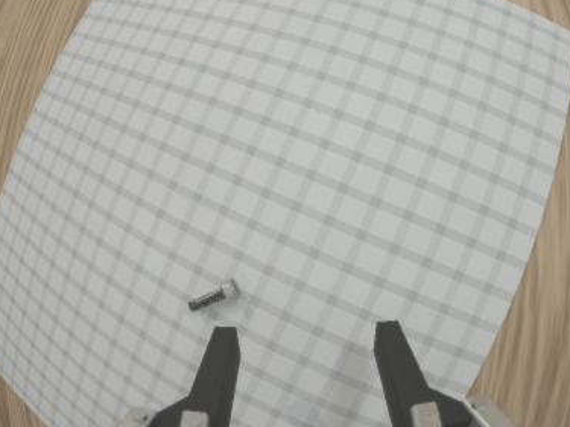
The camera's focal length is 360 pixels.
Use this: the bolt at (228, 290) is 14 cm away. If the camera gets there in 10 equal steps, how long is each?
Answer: 1.4 cm.
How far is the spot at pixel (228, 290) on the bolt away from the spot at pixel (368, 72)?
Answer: 11 cm.
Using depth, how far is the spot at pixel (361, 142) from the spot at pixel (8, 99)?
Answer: 25.2 cm.
